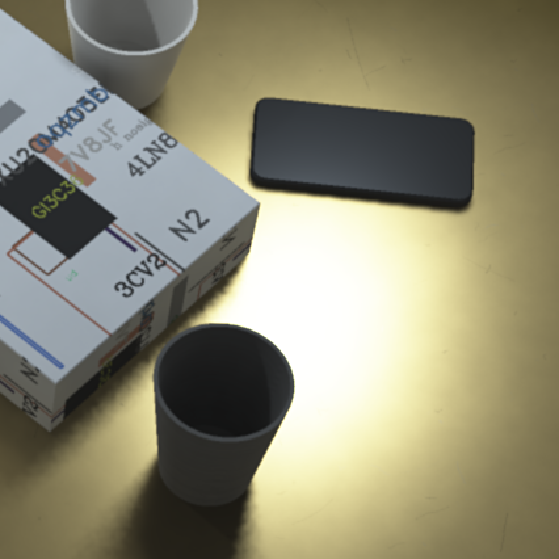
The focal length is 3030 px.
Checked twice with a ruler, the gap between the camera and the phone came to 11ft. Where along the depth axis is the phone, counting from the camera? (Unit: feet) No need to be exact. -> It's 11ft.
